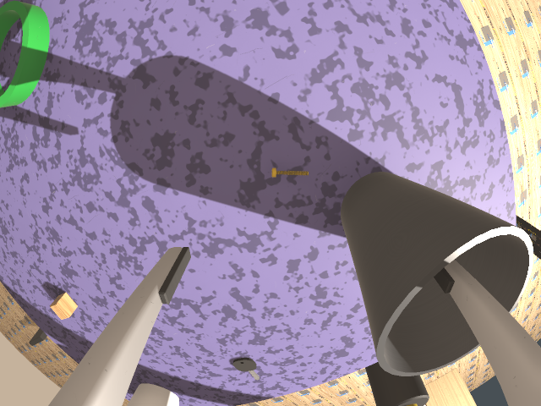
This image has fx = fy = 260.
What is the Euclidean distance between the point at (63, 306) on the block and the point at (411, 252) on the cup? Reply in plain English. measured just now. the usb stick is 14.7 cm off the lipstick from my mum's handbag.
Roughly 30.8 cm.

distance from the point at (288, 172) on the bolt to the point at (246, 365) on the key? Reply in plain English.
~21.1 cm

